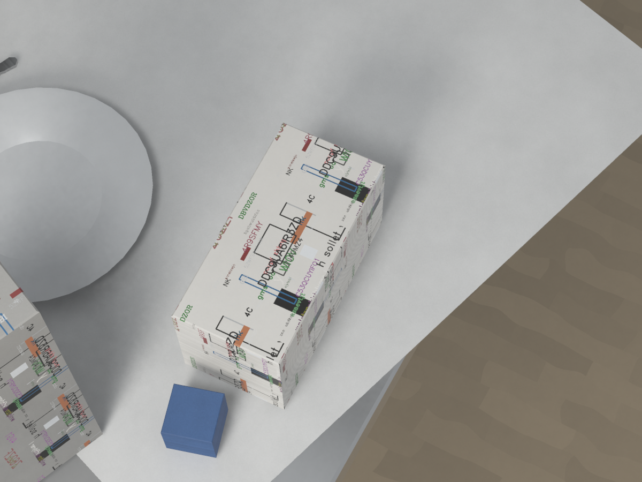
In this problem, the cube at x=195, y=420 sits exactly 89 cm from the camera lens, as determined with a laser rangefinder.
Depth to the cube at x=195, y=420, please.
89 cm

